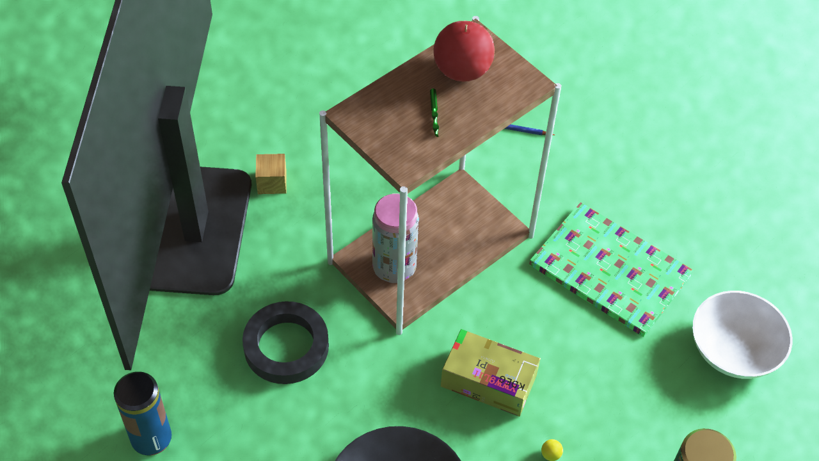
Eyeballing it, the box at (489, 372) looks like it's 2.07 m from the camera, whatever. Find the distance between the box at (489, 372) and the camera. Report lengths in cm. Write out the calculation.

Physical span: about 7.9 cm
Endpoints: (478, 400), (500, 344)
Span in the image = sqrt((500 - 478)^2 + (400 - 344)^2) = 60 px
Focal length: about 1240 px
Depth = focal length * physical span / span in the image = 1240 * 7.9 / 60 = 163.3 cm
